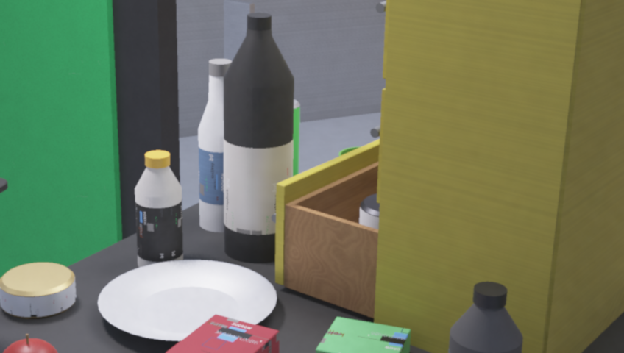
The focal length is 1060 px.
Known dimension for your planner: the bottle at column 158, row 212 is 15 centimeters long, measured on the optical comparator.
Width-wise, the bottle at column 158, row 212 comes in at 6.1 centimeters.
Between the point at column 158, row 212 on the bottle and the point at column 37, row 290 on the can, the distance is 19.5 centimeters.
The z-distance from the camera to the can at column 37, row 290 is 129.3 centimeters.
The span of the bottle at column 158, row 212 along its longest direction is 15 centimeters.
